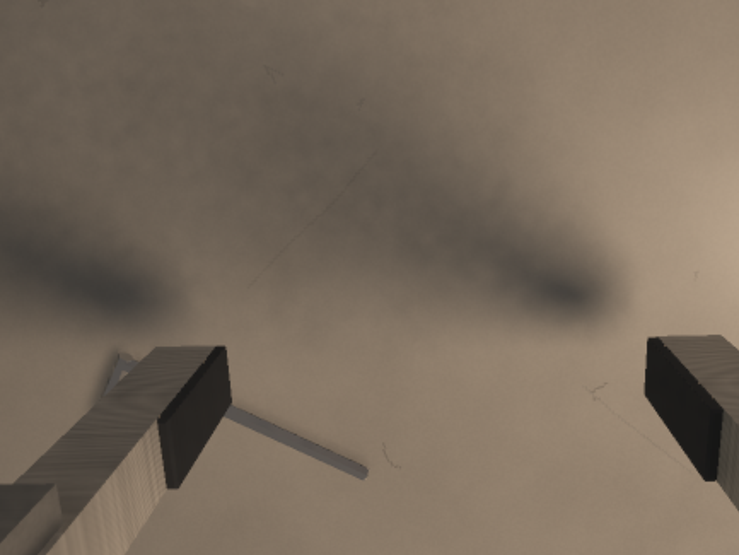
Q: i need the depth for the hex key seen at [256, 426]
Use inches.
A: 6.5
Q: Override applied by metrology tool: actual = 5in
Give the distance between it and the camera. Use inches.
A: 5
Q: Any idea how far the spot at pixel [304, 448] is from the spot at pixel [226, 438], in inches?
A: 0.6
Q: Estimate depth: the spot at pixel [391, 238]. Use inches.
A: 4.5
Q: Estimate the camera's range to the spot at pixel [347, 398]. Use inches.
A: 5
